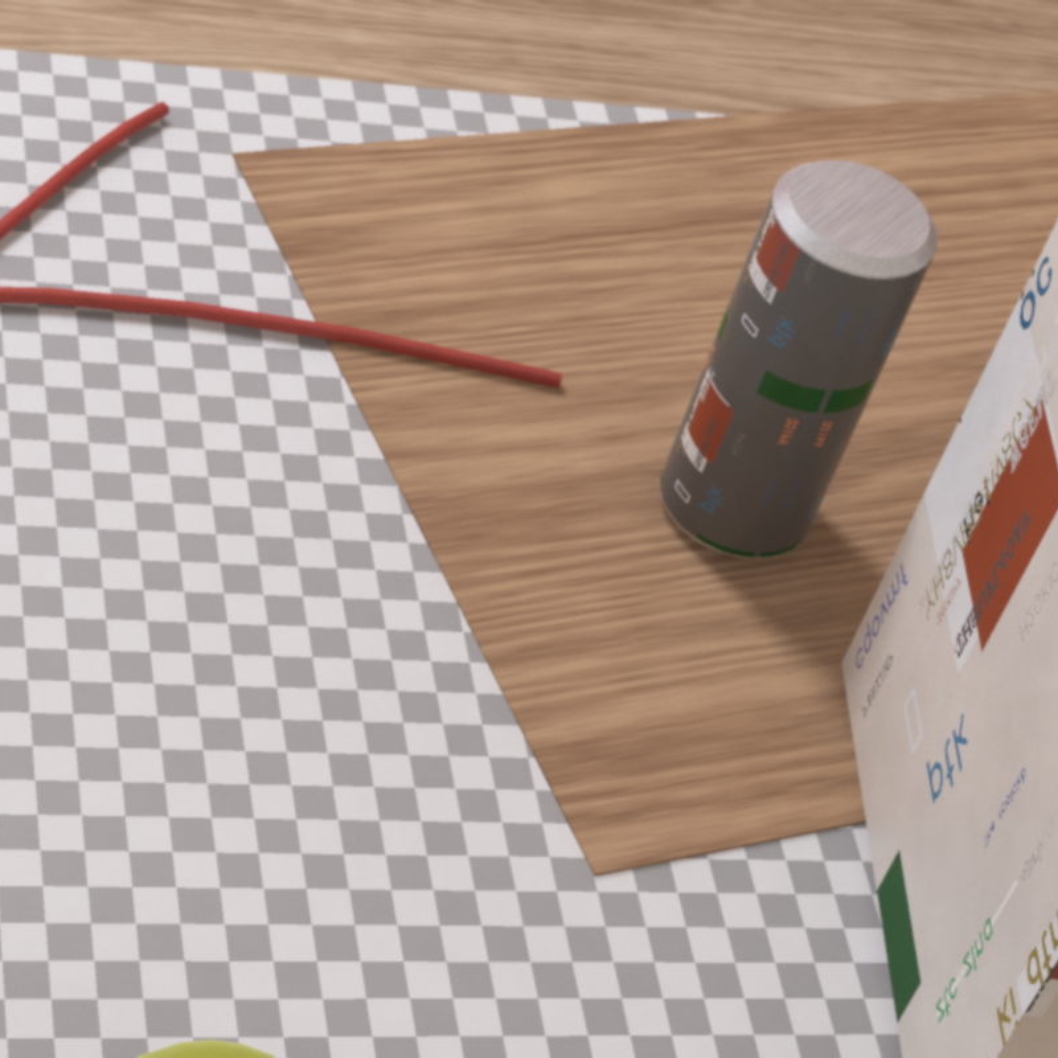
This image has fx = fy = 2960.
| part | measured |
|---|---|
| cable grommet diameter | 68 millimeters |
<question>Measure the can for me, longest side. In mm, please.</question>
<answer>139 millimeters</answer>
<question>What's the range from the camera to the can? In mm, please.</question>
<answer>913 millimeters</answer>
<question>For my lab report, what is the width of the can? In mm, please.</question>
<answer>52 millimeters</answer>
